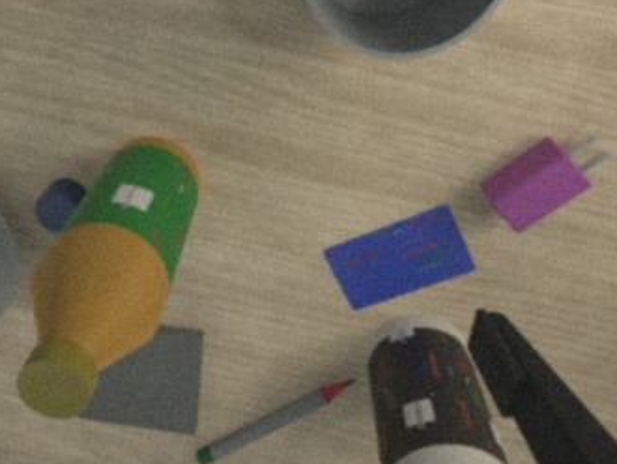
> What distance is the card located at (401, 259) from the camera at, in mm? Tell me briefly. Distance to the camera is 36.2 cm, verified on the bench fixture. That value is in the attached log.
The stated value is 362 mm.
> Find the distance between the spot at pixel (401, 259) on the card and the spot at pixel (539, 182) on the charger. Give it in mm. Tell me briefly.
Straight line: 81 mm.
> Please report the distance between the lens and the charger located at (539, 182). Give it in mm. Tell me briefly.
314 mm.
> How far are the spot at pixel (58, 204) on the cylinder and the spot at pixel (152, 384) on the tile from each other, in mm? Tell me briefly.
Straight line: 134 mm.
